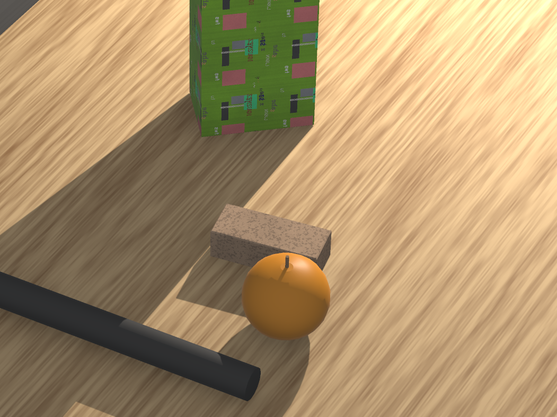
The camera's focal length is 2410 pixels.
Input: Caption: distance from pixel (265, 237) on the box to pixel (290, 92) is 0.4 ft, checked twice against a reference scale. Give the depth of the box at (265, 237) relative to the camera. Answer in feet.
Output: approximately 4.5 ft
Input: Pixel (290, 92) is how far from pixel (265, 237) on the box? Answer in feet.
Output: 0.4 ft
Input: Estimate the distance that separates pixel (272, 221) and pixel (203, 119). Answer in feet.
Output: approximately 0.3 ft
